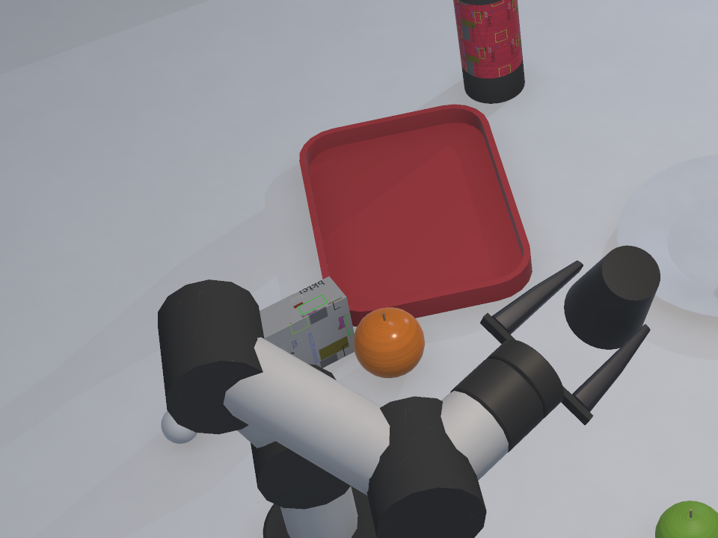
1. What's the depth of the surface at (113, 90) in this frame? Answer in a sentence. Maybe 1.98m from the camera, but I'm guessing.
In camera coordinates, the surface at (113, 90) has a depth of 2.23m.
